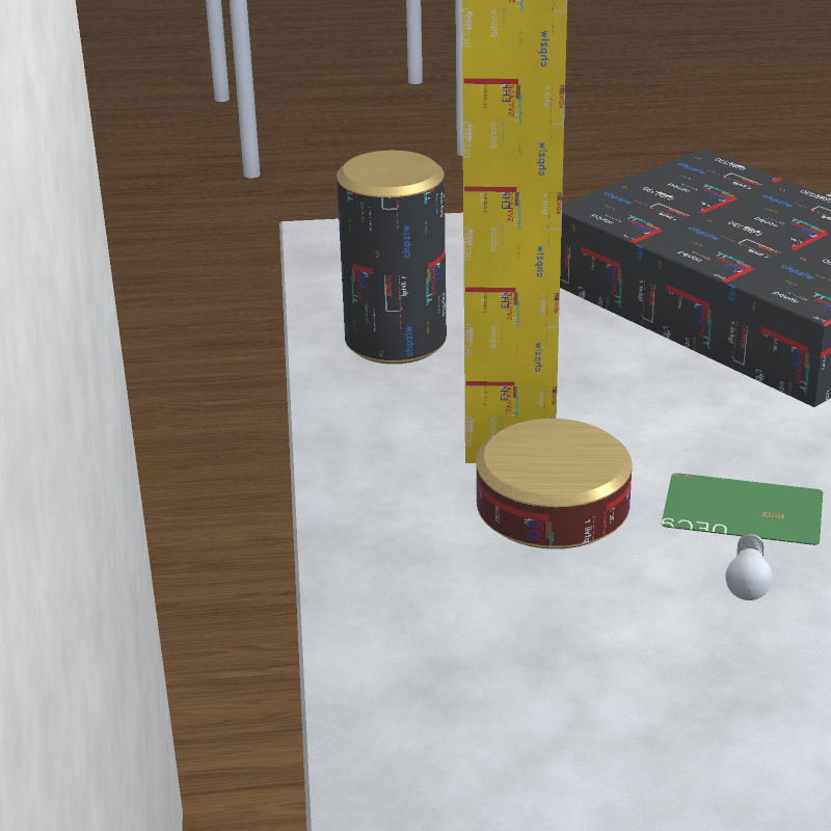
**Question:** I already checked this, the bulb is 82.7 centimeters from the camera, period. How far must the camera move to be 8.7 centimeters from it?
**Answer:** 74 centimeters.

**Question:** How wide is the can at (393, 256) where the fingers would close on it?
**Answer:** Roughly 6.4 centimeters.

